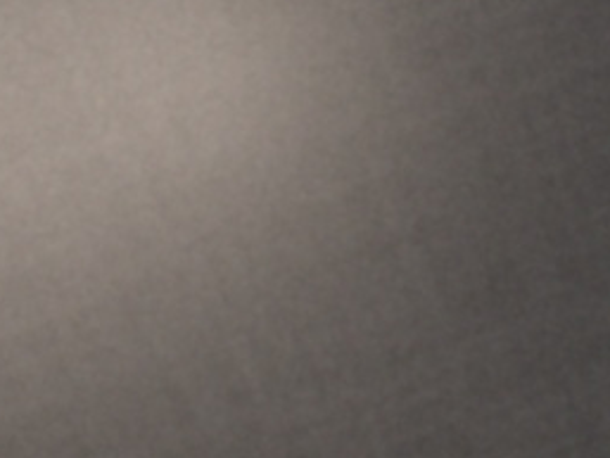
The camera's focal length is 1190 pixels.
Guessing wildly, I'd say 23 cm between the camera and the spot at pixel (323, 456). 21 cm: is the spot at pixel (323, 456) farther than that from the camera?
nope

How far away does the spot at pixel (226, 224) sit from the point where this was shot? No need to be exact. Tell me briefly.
About 17 cm from the camera.

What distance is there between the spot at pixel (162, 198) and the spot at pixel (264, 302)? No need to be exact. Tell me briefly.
Estimated: 2 cm.

